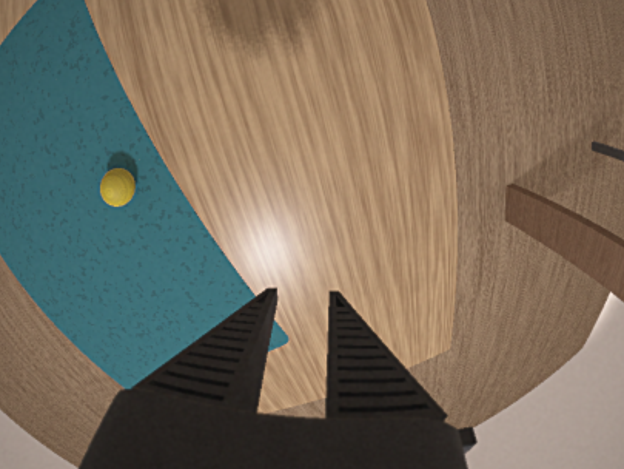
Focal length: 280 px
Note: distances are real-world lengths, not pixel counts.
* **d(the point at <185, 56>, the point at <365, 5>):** 21 cm
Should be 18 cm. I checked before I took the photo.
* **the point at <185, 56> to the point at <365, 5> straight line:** 18 cm
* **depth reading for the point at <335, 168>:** 28 cm
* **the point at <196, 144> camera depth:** 24 cm
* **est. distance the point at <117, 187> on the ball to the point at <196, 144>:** 9 cm
